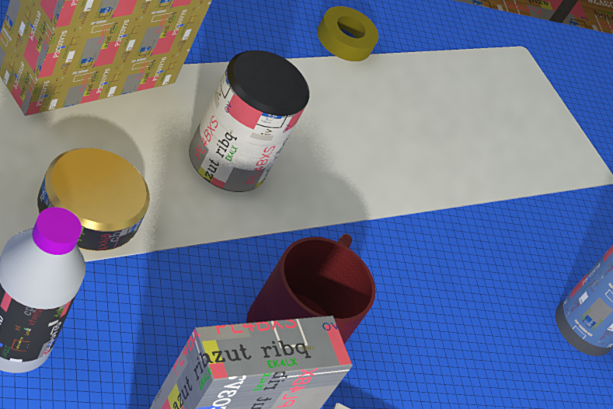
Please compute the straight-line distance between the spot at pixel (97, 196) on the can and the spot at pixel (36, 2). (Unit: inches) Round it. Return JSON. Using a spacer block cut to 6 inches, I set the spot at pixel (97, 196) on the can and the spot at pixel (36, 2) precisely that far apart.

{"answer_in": 6}

